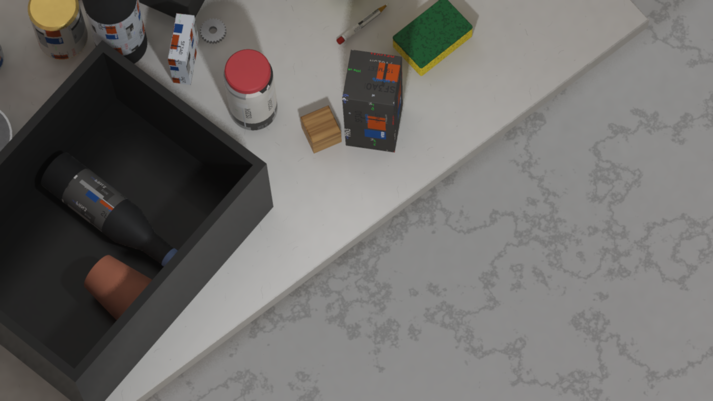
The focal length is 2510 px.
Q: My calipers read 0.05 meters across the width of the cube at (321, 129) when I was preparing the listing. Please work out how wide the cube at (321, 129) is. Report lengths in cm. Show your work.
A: Actual span = 5.0 cm (from the question)
No estimate is needed, so the answer is 5.0 cm.
